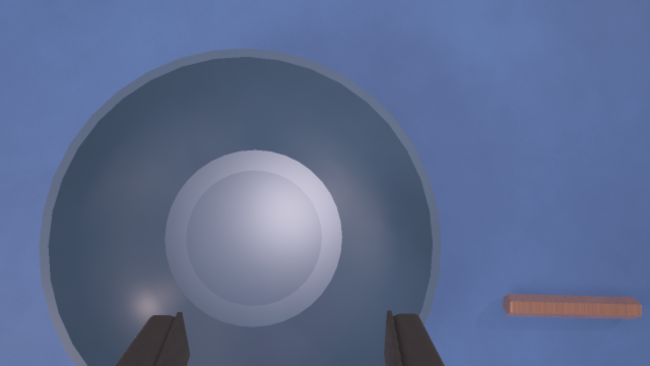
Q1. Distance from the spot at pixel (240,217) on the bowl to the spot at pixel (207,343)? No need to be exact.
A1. Roughly 0.05 m.

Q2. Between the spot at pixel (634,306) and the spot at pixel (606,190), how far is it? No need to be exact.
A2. Looks like 0.05 m.

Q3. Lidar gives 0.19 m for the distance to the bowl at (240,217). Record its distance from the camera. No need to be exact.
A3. It's 0.19 m, as stated.

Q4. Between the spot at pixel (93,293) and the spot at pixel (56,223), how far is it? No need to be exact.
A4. 0.03 m

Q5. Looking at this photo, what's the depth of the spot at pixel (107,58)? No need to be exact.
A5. Depth: 0.19 m.

